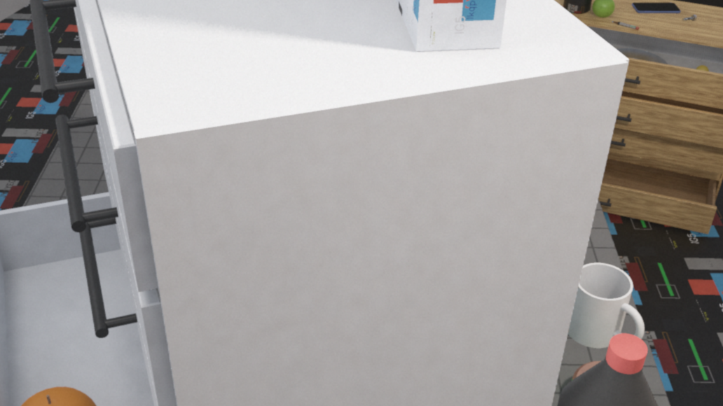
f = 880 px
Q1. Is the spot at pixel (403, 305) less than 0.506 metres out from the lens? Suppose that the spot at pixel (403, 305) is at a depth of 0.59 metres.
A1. Nope.

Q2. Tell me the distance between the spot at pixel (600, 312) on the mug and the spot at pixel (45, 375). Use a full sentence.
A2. Between the spot at pixel (600, 312) on the mug and the spot at pixel (45, 375), the distance is 0.656 metres.

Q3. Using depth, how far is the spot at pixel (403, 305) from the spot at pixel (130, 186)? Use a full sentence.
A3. The spot at pixel (403, 305) and the spot at pixel (130, 186) are 0.204 metres apart.

